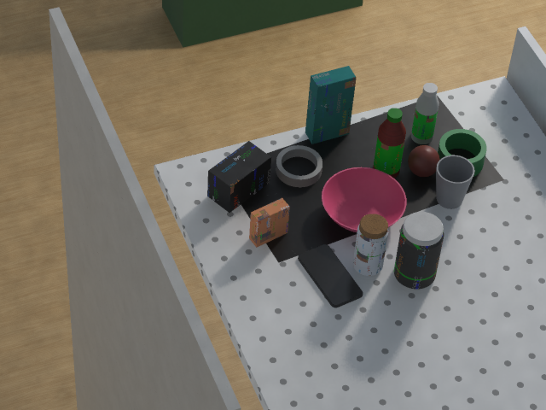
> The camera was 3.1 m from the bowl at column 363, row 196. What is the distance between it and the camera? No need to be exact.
3.1 m
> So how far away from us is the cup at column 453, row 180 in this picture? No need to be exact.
3.1 m
